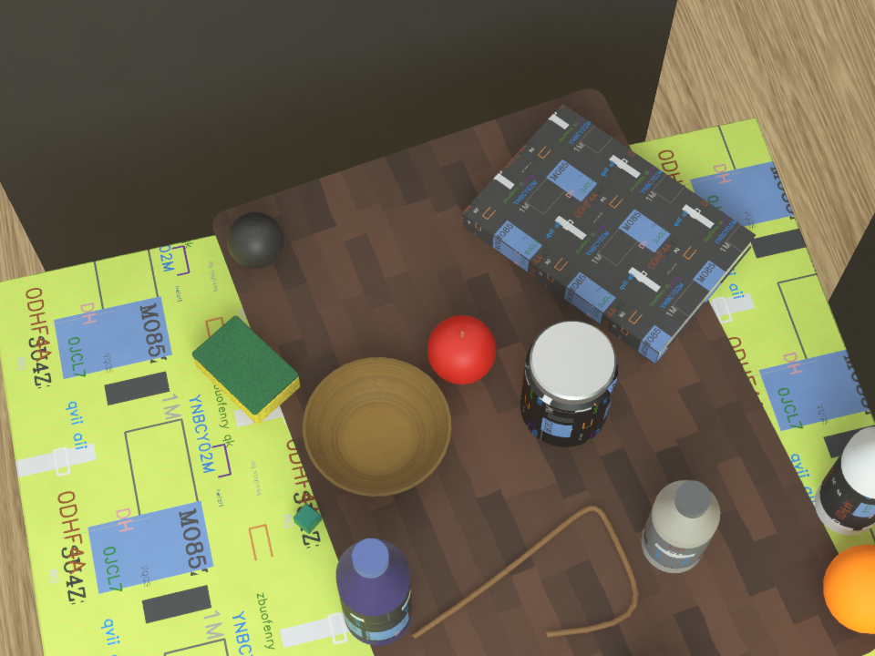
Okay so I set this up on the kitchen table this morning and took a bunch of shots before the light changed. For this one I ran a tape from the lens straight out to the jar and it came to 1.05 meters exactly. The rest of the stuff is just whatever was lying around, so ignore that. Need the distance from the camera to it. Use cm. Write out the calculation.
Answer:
Distance from the camera ≈ 105.0 cm (from the question)
No estimate is needed, so the answer is 105.0 cm.
